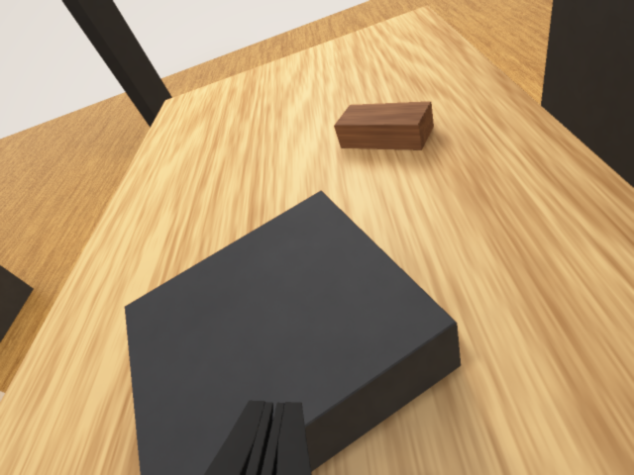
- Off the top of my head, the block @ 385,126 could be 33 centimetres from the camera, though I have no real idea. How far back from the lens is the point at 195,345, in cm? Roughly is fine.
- 24 centimetres
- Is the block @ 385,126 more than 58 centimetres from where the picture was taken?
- No
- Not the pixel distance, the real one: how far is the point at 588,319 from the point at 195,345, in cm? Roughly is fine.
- 24 centimetres
